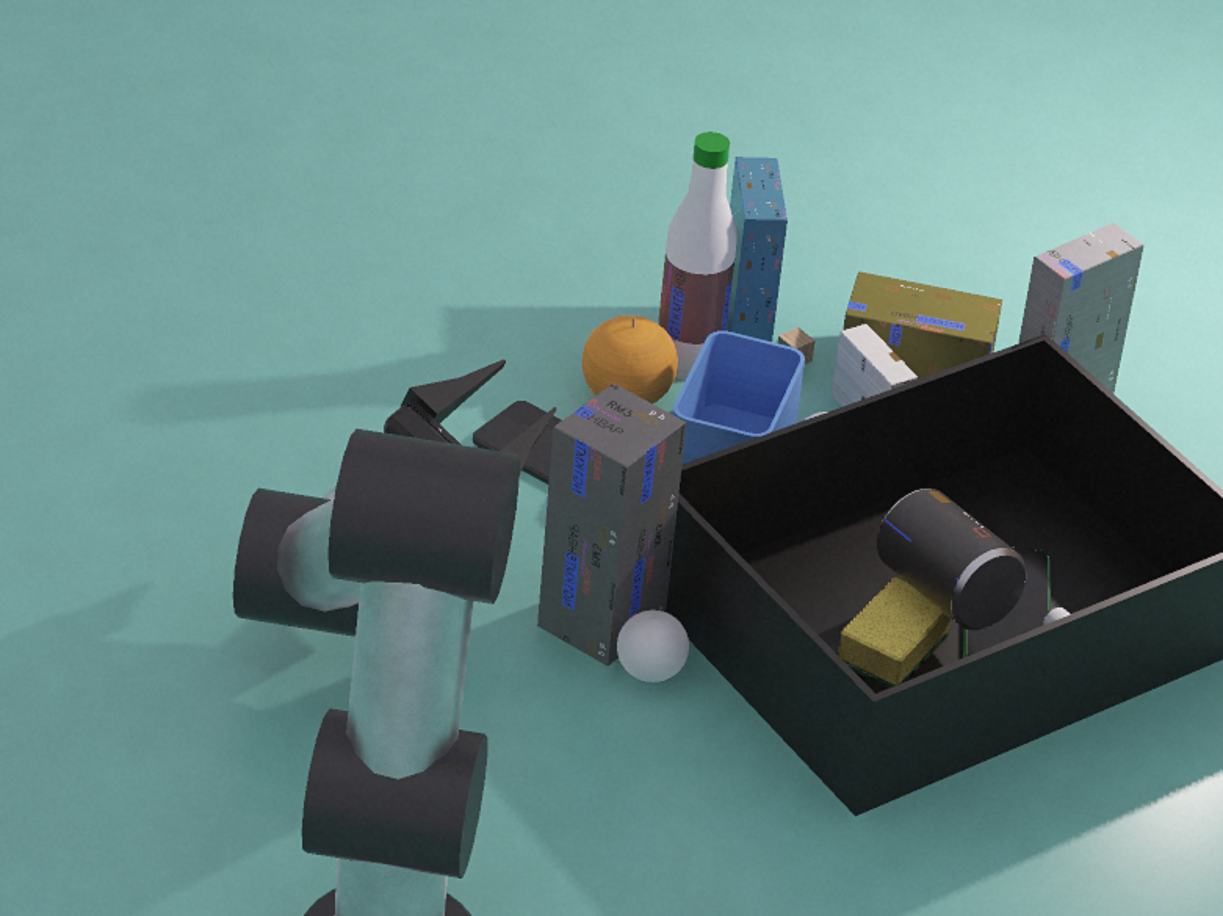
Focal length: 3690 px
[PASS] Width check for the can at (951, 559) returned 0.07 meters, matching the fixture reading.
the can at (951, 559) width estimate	0.07 meters
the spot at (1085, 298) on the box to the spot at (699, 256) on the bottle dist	0.32 meters
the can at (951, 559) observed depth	2.83 meters
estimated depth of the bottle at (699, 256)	3.05 meters
